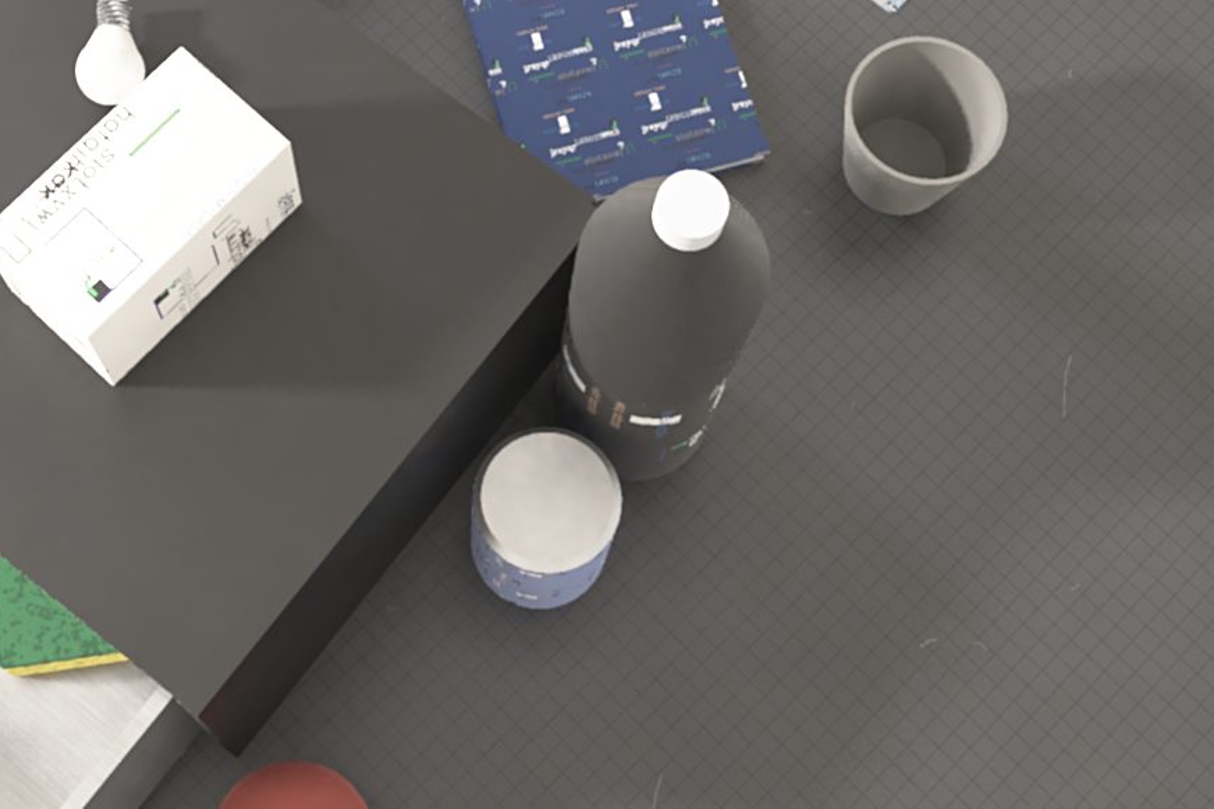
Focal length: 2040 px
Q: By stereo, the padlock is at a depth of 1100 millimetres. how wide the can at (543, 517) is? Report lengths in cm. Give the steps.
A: Depth ≈ 100.7 cm
Edge pixels: (472, 515), (616, 521)
Apparent size = sqrt((616 - 472)^2 + (521 - 515)^2) = 144 px
Physical size = depth * apparent size / focal length = 100.7 * 144 / 2040 = 7.1 cm
